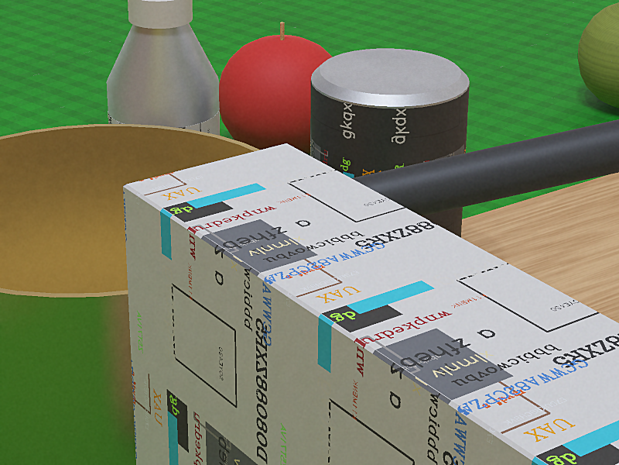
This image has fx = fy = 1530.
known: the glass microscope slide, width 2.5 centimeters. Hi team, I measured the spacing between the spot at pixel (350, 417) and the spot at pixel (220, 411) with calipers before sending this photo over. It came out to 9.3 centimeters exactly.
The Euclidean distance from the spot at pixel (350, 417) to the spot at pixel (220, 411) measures 9.3 centimeters.
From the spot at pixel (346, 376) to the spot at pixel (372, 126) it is 44.1 centimeters.
